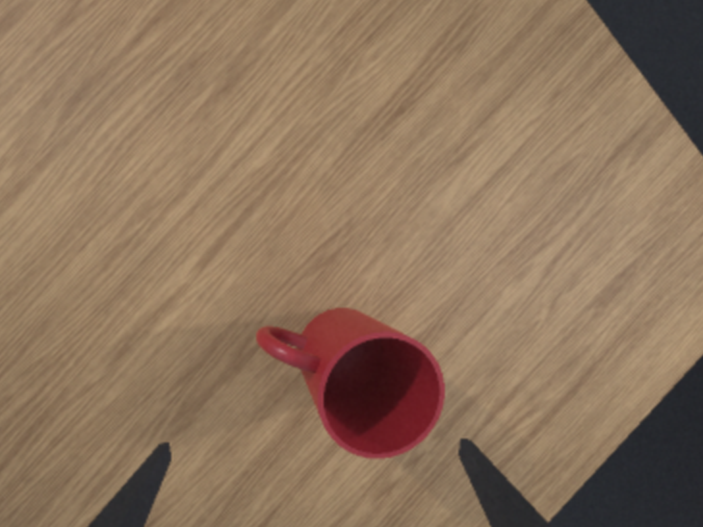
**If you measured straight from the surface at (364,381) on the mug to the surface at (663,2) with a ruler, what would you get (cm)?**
157.5

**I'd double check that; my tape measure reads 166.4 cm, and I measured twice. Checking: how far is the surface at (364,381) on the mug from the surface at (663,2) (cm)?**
166.4

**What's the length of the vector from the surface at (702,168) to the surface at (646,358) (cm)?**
17.8

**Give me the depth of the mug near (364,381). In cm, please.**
31.7

